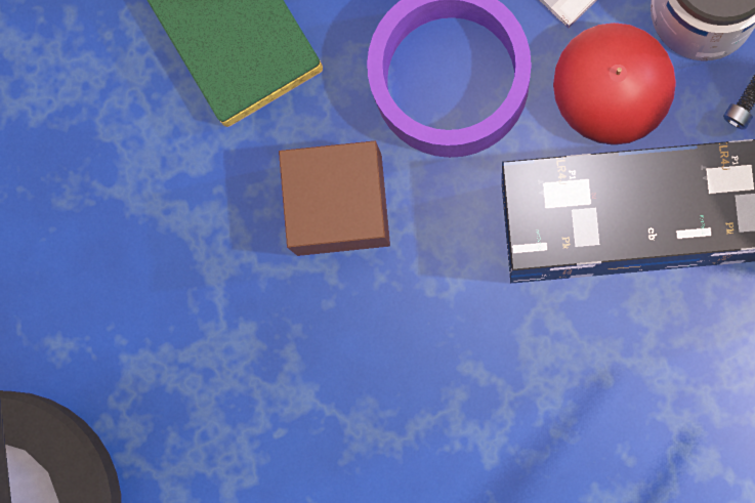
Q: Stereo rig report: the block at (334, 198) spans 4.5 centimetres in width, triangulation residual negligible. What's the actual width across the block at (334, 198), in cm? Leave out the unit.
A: 4.5
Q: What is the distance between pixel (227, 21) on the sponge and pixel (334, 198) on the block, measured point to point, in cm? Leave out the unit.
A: 10.4
